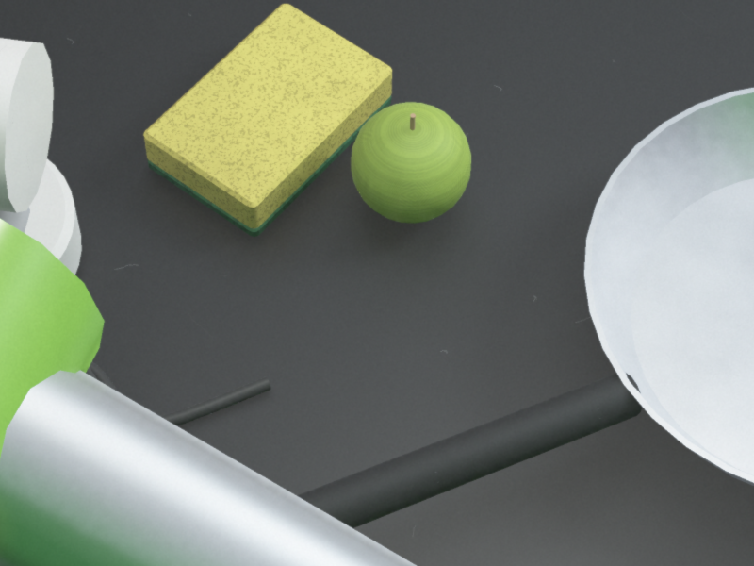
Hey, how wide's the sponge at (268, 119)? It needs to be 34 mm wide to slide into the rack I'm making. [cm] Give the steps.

Distance from the camera ≈ 100.6 cm
Edges: (216, 64), (322, 170)
Apparent size = √((322 − 216)² + (170 − 64)²) = 150 px
Focal length ≈ 1960 px
Real size = distance from the camera × apparent size ÷ focal length = 100.6 × 150 ÷ 1960 = 7.7 cm
